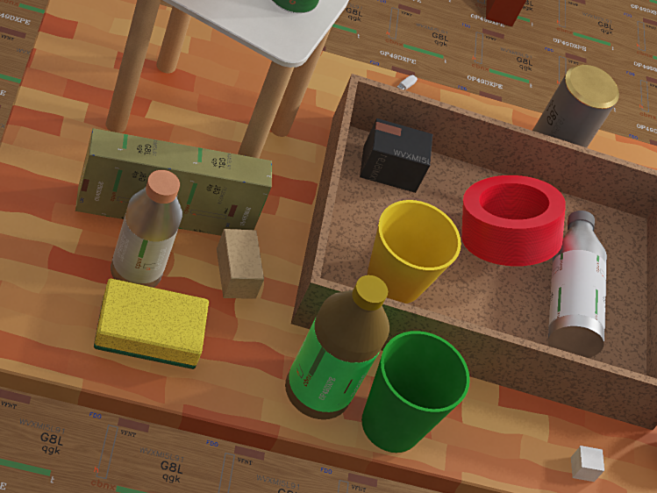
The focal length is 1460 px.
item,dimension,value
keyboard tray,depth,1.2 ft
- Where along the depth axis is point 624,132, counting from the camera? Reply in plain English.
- The range from the camera to point 624,132 is 10 ft.
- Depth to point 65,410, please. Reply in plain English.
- Seen from the camera, point 65,410 lies at a depth of 7.6 ft.
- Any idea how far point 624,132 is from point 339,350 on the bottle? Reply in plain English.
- The straight-line distance between point 339,350 on the bottle and point 624,132 is 6.1 ft.
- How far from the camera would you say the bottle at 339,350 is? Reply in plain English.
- The range from the camera to the bottle at 339,350 is 4.4 ft.
